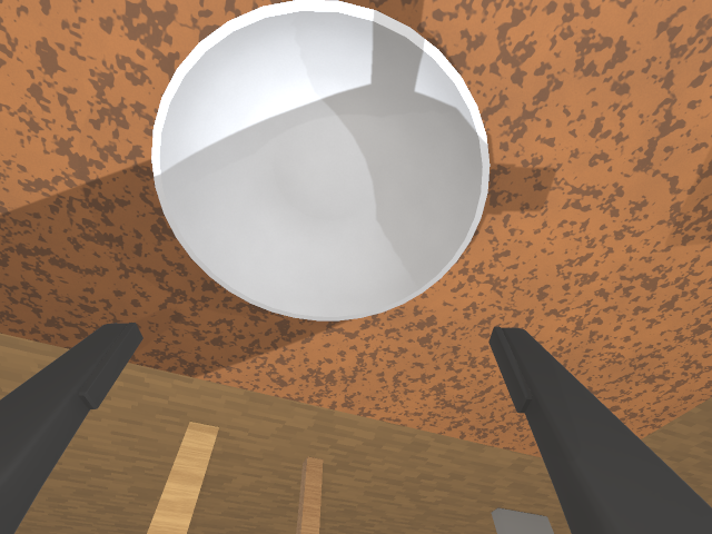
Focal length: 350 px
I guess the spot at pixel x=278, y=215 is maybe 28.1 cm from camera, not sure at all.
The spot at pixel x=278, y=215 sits 19.9 cm from the camera.
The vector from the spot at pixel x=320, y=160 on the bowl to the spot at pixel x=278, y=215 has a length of 4 cm.
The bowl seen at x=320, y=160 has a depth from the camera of 18.2 cm.
